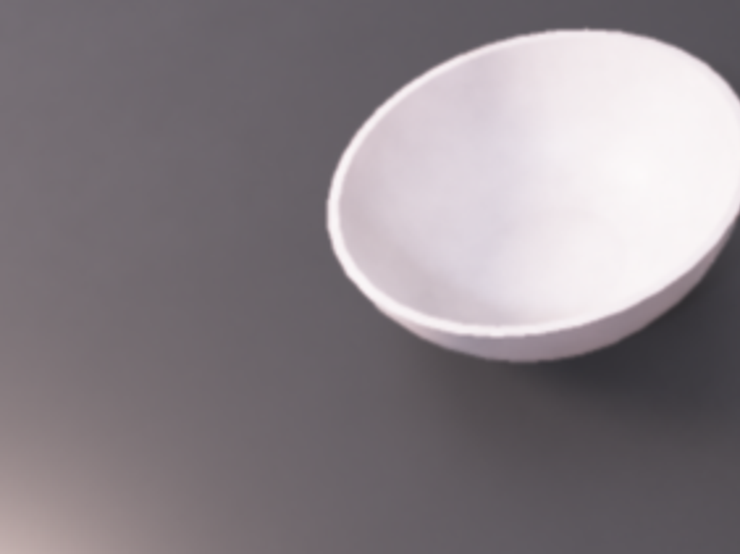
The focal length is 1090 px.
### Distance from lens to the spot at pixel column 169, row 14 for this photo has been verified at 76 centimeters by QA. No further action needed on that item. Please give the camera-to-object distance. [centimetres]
76 centimeters

